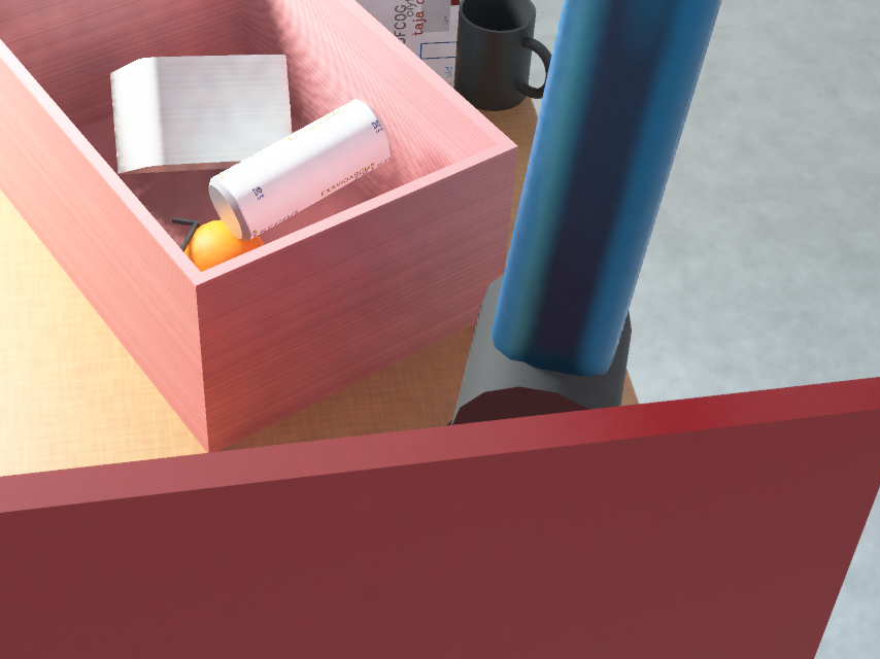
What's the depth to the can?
1176 millimeters

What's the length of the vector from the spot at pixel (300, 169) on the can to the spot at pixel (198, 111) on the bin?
103 millimeters

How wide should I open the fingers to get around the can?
52 millimeters

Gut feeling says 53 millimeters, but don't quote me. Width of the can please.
52 millimeters

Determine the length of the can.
139 millimeters

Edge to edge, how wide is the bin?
86 millimeters

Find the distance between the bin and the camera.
1216 millimeters

